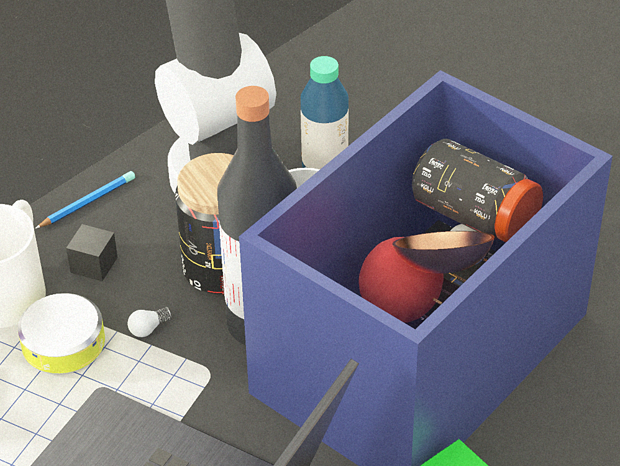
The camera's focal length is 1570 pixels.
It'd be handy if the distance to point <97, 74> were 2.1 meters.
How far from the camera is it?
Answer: About 2.16 meters.
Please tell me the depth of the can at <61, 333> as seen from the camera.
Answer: About 1.57 meters.
